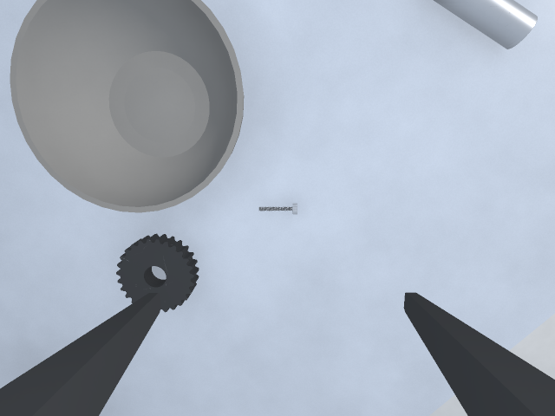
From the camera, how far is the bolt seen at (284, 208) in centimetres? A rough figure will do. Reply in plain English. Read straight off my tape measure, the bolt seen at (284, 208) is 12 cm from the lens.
The distance between the lens and the bolt seen at (284, 208) is 12 cm.
